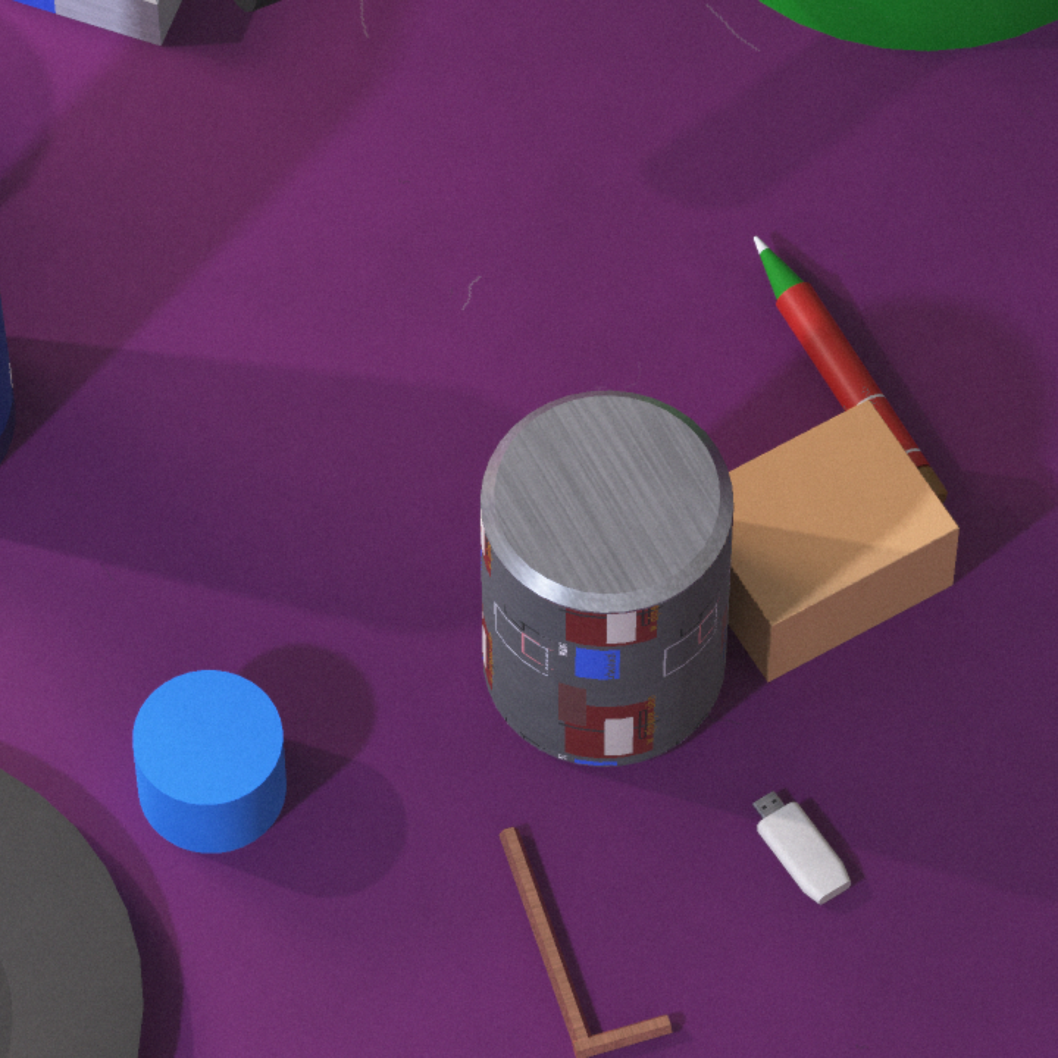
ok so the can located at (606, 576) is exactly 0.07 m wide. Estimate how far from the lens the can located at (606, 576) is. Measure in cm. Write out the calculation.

Physical size ≈ 7.0 cm (your figure)
Edges: (482, 578), (729, 578)
Size in pixels = 729 - 482 = 247 px
Focal length ≈ 6930 px
Distance from the camera = focal length * physical size / size in pixels = 6930 * 7.0 / 247 = 196.4 cm
